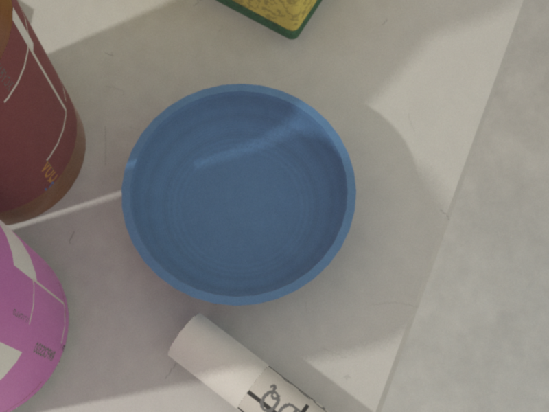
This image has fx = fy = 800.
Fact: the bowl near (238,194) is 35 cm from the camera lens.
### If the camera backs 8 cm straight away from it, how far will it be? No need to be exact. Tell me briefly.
That would be 43 cm.

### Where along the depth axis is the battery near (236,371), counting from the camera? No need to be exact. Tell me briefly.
It's 31 cm away.

